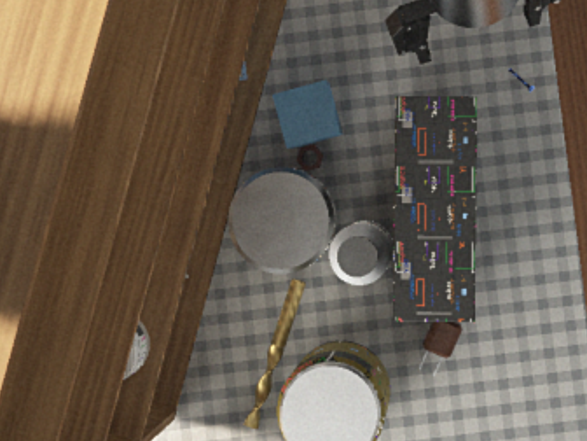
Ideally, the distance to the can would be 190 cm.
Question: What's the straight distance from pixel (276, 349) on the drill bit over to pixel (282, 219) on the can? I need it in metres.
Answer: 0.11 m

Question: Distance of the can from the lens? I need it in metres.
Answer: 1.42 m

